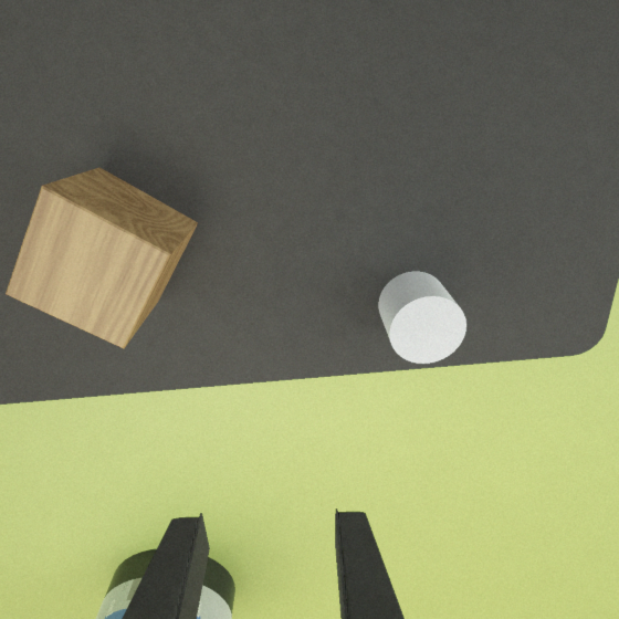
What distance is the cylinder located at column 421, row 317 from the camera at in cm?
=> 13.9 centimeters
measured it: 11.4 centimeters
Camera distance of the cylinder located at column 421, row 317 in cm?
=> 11.4 centimeters
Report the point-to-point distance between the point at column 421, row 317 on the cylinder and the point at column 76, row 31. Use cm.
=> 11 centimeters
